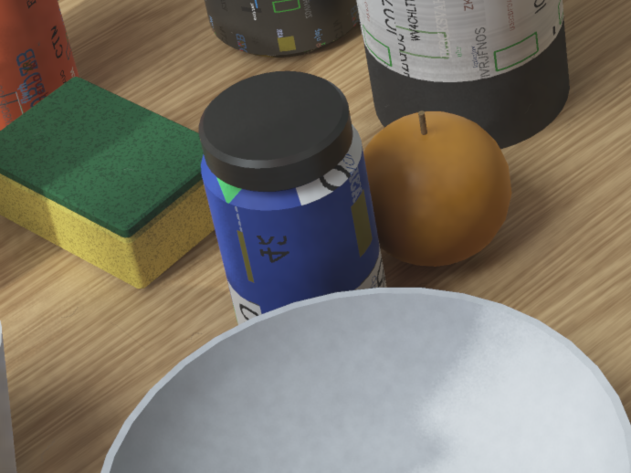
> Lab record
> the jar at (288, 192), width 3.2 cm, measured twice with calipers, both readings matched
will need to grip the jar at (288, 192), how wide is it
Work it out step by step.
Real size: about 3.2 cm (your figure)
Answer: 3.2 cm
